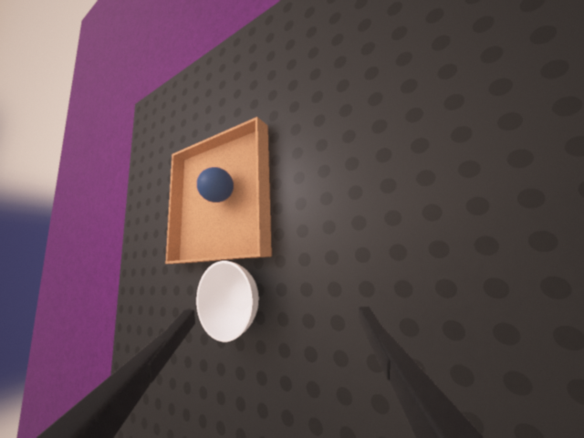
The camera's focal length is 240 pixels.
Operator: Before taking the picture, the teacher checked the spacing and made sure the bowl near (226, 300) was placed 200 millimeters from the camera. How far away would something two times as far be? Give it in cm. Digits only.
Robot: 40
